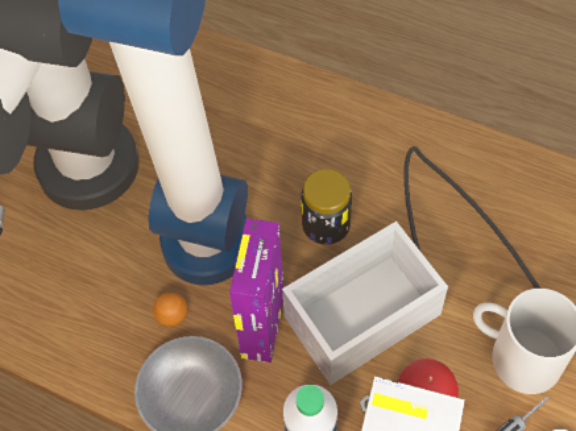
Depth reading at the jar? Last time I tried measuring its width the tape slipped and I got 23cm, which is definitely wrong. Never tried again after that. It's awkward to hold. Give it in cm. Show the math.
Real span ≈ 6.2 cm
Edge pixels: (302, 206), (351, 206)
Apparent span = 351 - 302 = 49 px
Focal length ≈ 950 px
Distance from the camera = focal length * real span / apparent span = 950 * 6.2 / 49 = 120.2 cm
